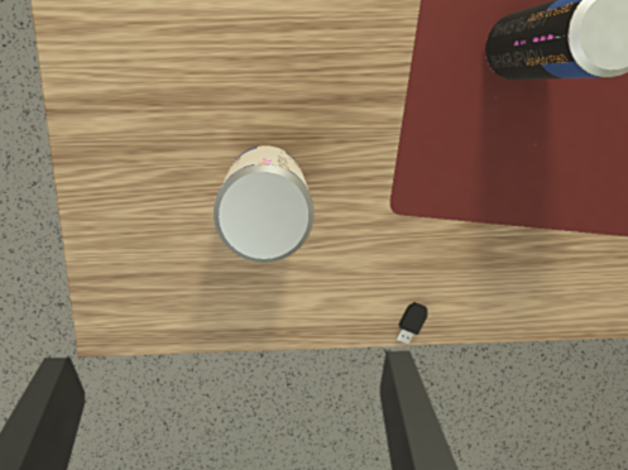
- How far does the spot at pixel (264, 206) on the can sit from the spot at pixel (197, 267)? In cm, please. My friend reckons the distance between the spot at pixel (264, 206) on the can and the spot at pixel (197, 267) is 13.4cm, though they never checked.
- 16 centimetres
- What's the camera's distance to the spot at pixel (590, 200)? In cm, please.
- 48.8 centimetres
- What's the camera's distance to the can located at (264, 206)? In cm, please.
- 34.2 centimetres
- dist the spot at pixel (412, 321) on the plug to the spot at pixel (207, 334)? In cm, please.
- 18.9 centimetres
